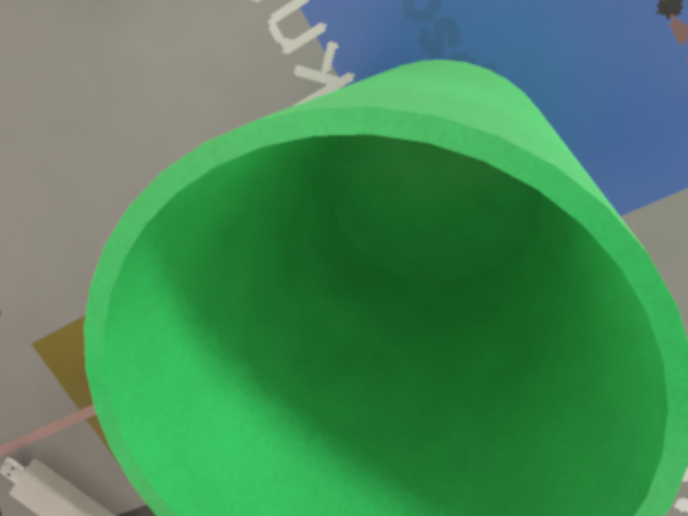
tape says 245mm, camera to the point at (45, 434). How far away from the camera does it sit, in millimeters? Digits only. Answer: 245
